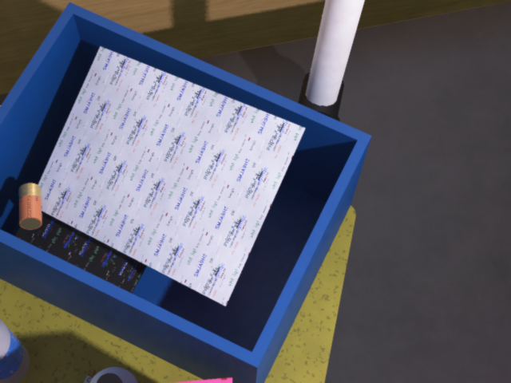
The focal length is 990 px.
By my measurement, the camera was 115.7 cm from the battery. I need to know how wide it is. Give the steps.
Depth = 115.7 cm (given)
Opposite edges: (19, 206), (41, 206)
Size in pixels = 41 - 19 = 22 px
Physical size = depth * size in pixels / focal length = 115.7 * 22 / 990 = 2.6 cm
